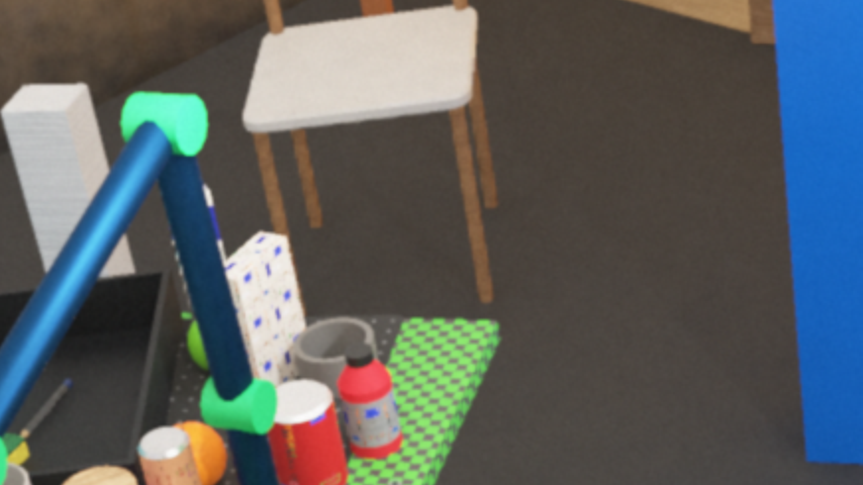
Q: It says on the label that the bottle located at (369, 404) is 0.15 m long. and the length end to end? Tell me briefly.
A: It's 0.15 m, as stated.
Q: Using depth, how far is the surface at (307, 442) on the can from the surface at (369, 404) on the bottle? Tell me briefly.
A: 0.11 m
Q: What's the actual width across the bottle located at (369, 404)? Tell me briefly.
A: 0.06 m wide.
